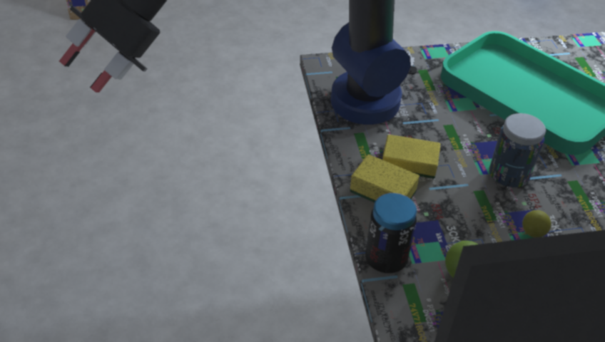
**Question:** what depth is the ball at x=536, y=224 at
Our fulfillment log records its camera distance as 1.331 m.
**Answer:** 1.331 m

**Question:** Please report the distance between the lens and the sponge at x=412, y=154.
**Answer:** 1.463 m

